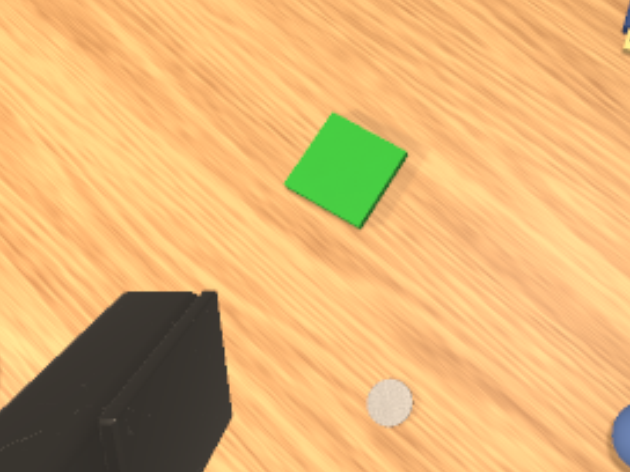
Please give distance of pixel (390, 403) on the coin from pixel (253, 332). roughly 3 inches
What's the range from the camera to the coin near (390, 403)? Roughly 13.6 inches.
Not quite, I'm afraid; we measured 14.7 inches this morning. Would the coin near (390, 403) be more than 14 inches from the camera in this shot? yep
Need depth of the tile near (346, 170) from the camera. 15.9 inches from the camera.
